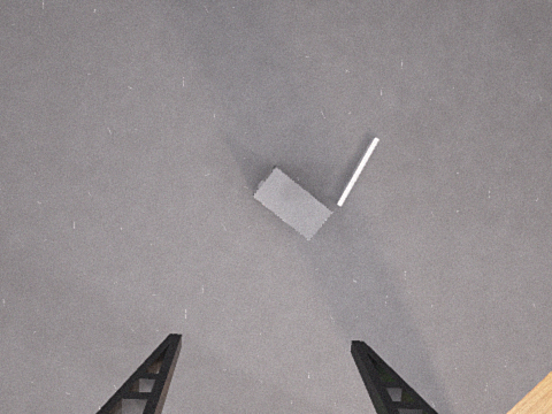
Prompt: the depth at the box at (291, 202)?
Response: That's 395 millimeters.

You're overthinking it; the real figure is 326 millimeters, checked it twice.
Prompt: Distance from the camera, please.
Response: 326 millimeters.

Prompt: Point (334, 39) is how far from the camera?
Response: Depth: 338 millimeters.

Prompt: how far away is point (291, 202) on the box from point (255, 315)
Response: 118 millimeters

